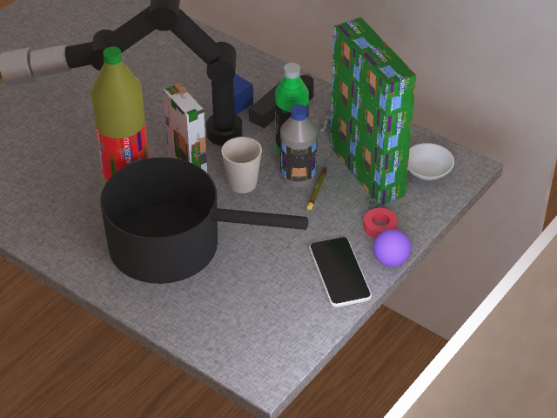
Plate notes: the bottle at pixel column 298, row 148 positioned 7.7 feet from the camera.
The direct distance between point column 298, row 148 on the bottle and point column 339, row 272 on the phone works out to 0.8 feet.
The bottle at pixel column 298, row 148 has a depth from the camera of 7.7 feet.
